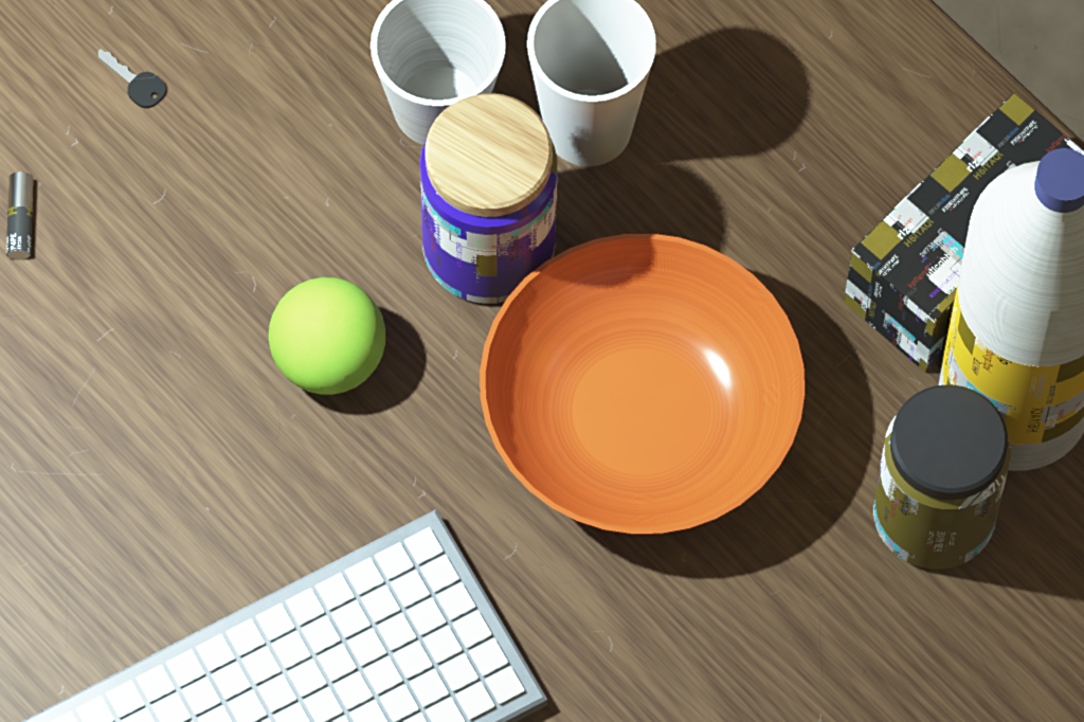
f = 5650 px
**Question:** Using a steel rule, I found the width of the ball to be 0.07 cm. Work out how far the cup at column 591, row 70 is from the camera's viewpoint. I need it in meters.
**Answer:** about 3.3 m

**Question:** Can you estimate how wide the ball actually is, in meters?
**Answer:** That 0.07 cm doesn't fit this picture. I'd estimate 0.07 m.

